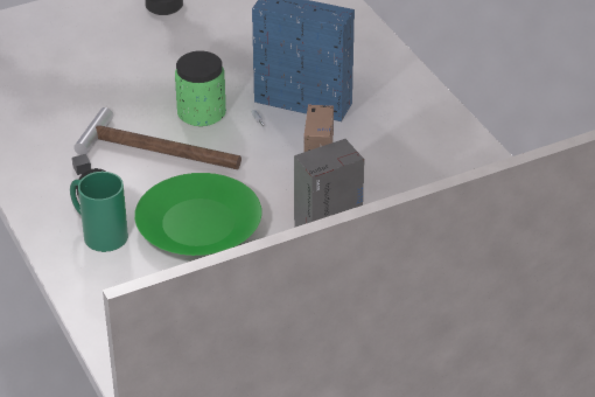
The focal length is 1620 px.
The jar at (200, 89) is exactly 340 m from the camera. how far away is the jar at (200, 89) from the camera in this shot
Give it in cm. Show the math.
340 m can't be right, so I'll go by the picture.
Real size ≈ 8.4 cm
Edges: (176, 89), (224, 87)
Apparent size = √((224 − 176)² + (89 − 87)²) = 48 px
Depth = focal length × real size / apparent size = 1620 × 8.4 / 48 = 283.5 cm
